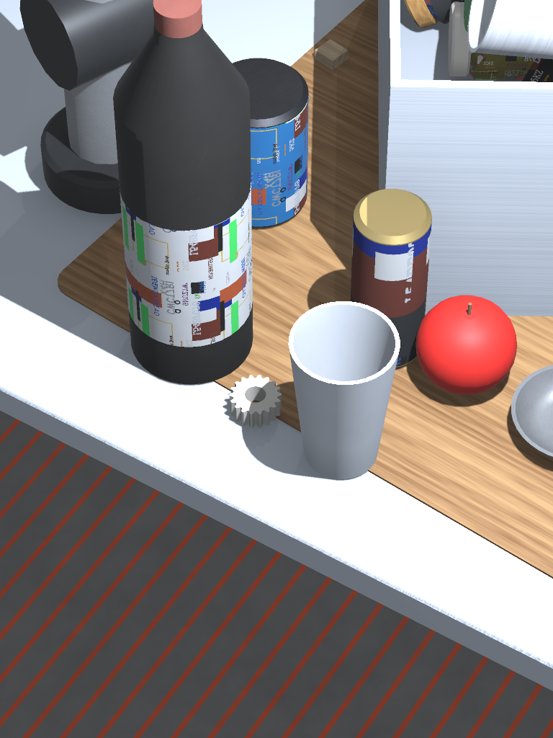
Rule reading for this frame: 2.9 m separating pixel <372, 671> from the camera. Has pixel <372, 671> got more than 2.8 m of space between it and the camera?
Yes
